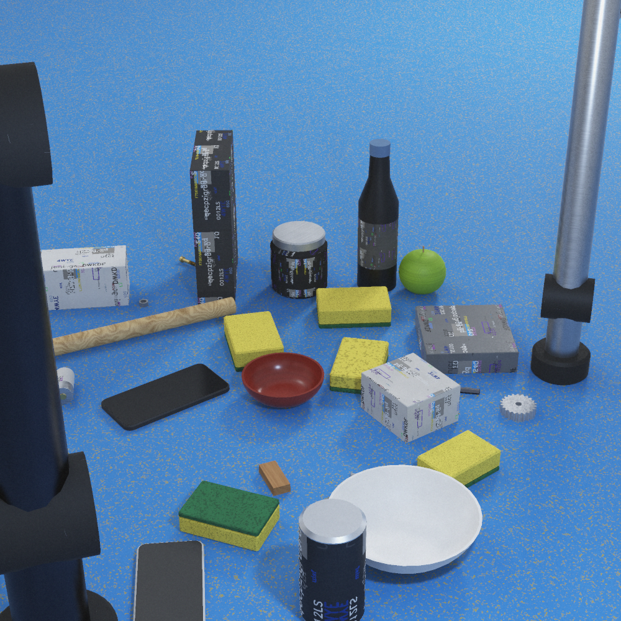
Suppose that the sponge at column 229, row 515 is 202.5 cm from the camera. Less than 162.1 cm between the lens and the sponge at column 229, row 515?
No

